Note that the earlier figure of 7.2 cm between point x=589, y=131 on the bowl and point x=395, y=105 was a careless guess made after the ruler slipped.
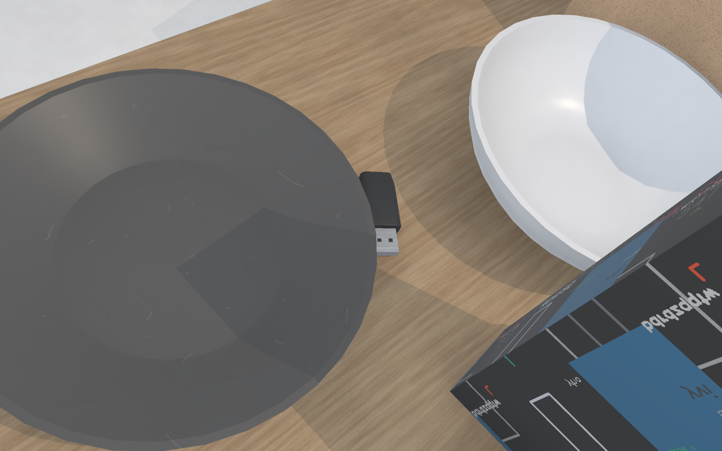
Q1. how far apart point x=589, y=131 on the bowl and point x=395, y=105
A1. 11.4 cm

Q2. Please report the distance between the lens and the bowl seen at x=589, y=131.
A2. 33.4 cm

